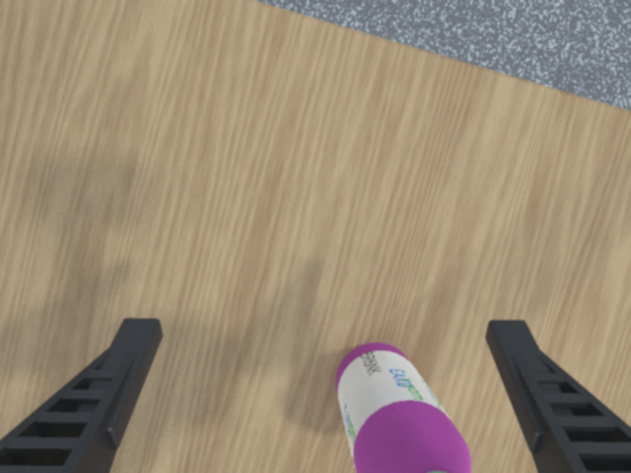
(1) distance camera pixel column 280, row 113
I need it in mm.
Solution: Its depth is about 267 mm.
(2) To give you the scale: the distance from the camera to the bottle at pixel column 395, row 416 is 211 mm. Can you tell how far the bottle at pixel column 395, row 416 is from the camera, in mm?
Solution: The stated value is 211 mm.
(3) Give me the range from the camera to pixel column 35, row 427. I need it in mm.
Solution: 111 mm.
